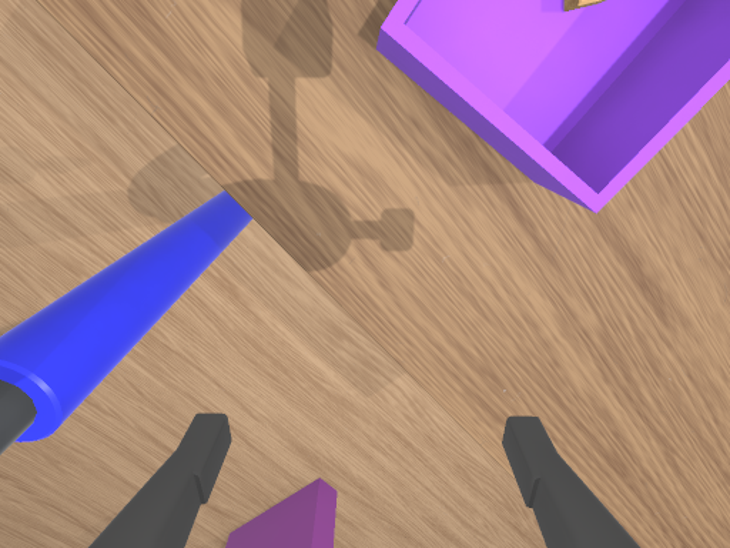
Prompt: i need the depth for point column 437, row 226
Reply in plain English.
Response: Along the camera's viewing axis, point column 437, row 226 is 27.9 cm out.

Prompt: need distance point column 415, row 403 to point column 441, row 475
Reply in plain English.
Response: Point column 415, row 403 and point column 441, row 475 are 38 cm apart.

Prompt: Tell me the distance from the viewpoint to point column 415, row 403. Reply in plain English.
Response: The camera is separated from point column 415, row 403 by 135.1 cm.

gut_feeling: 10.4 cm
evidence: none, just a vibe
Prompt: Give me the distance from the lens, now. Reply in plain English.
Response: The range from the camera to point column 415, row 403 is 135.1 cm.

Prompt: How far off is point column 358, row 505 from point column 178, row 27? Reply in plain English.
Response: Taking depth into account, point column 178, row 27 and point column 358, row 505 are 172.4 cm apart.

